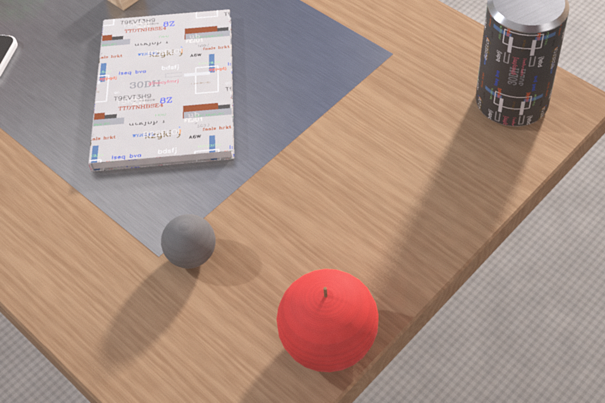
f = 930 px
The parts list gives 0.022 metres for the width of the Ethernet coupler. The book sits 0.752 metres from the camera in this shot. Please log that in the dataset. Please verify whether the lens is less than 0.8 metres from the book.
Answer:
Yes
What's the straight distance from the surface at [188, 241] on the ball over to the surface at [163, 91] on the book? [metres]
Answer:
Approximately 0.168 metres
